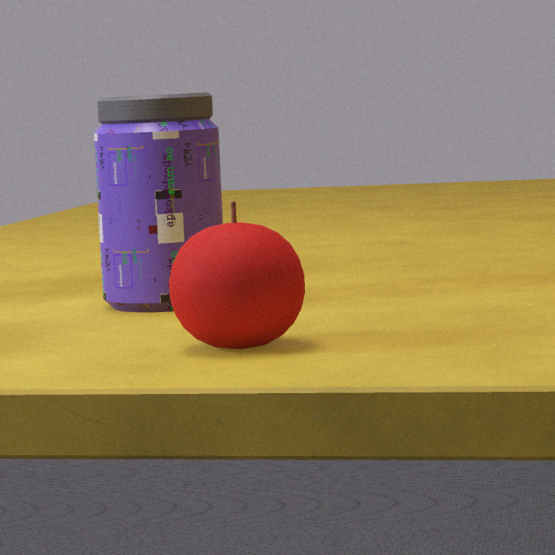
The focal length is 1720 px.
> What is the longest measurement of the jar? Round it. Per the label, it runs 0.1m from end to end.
0.1m
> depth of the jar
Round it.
Around 0.79m
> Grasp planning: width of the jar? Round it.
Around 0.06m
